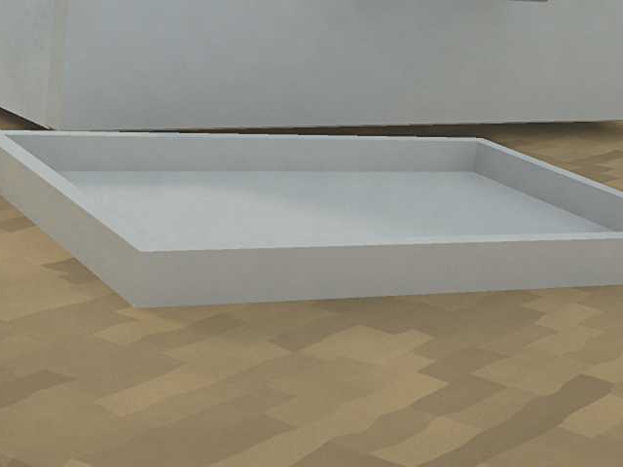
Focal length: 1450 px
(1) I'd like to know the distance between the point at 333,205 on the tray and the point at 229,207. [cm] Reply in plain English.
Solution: roughly 4.6 cm
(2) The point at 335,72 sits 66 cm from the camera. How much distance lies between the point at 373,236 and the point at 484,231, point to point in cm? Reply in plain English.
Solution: Straight line: 5.1 cm.
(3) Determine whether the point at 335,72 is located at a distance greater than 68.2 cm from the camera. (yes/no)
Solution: No
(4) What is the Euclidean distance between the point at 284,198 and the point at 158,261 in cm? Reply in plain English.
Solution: I get 14.4 cm.
